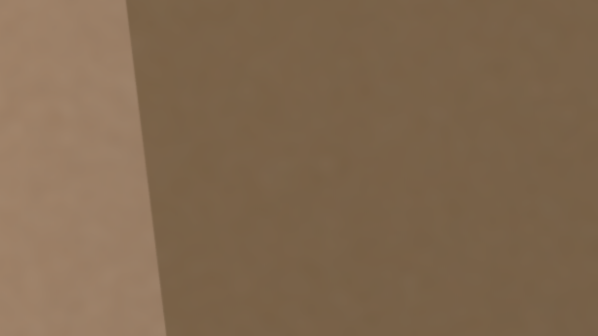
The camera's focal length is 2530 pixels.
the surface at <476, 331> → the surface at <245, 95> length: 3.4 cm
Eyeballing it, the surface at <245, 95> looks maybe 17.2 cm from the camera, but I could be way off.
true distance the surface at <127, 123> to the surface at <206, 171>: 0.7 cm
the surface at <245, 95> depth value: 18.9 cm
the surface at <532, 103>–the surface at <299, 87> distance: 2.1 cm
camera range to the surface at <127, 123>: 19 cm
